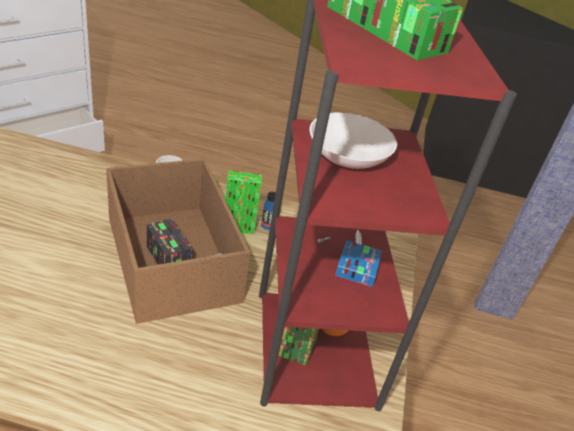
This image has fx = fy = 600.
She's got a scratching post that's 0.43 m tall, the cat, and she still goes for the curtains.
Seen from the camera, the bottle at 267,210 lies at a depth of 1.65 m.
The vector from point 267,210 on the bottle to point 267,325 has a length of 0.36 m.
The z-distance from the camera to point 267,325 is 1.41 m.
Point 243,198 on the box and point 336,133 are 0.52 m apart.
